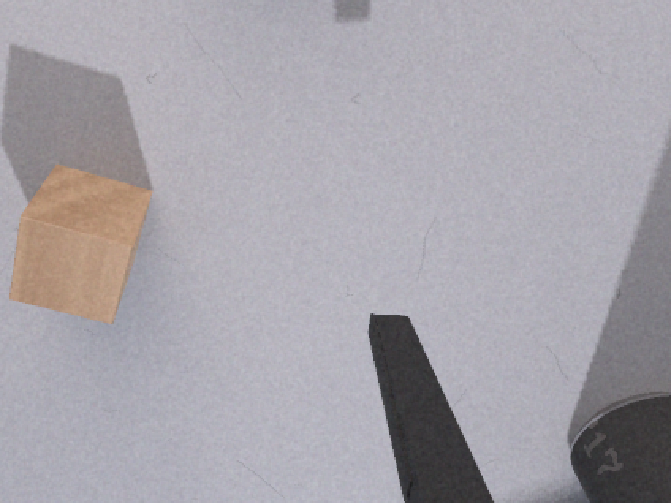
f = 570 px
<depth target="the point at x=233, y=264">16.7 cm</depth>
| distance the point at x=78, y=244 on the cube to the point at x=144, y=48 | 4.9 cm. |
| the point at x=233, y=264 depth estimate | 16.7 cm. |
